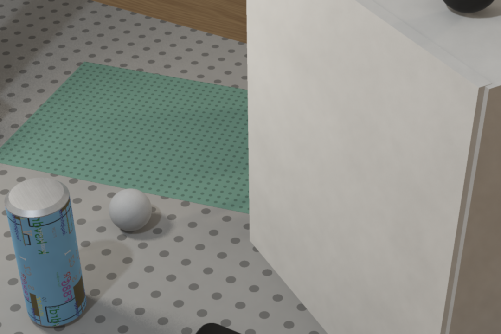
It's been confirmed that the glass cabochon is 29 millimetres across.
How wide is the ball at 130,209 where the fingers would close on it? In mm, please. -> 41
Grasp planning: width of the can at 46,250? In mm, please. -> 52
